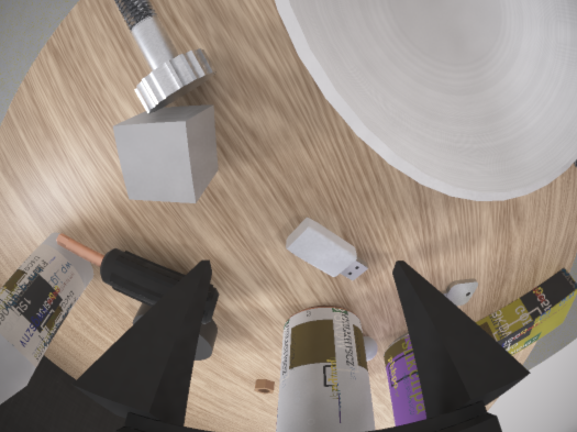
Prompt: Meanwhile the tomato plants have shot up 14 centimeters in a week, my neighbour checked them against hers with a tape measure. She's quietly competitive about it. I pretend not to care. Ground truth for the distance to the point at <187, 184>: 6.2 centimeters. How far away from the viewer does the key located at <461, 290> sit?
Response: about 10.8 centimeters

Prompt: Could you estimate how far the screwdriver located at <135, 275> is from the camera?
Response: about 9.5 centimeters

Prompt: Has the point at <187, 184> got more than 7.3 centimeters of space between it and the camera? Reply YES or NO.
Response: NO

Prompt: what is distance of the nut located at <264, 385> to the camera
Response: about 16.6 centimeters

